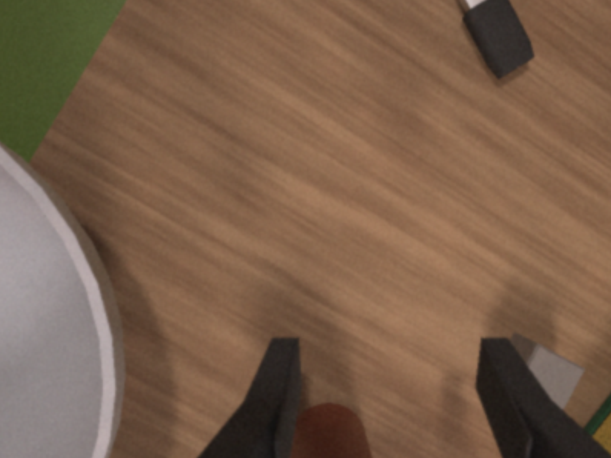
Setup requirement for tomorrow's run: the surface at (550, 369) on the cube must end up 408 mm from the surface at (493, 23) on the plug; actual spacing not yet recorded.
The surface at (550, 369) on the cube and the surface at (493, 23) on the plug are 128 mm apart.
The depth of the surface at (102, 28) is 182 mm.
